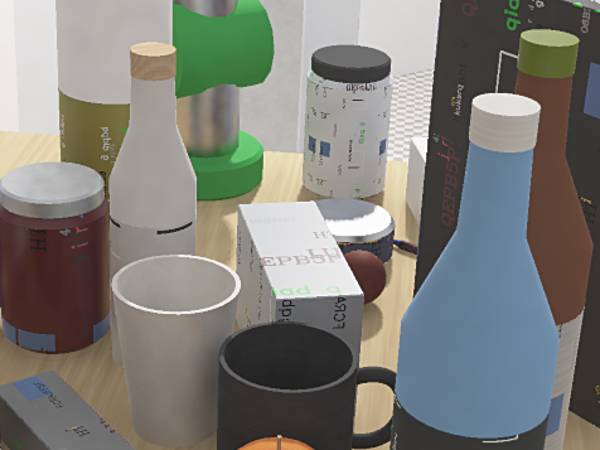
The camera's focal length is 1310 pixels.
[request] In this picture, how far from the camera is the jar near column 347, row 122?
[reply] 118.8 cm
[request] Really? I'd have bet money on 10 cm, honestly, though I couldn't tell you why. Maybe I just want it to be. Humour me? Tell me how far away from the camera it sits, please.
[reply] 118.8 cm
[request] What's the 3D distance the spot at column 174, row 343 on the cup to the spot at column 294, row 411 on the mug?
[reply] 9.2 cm
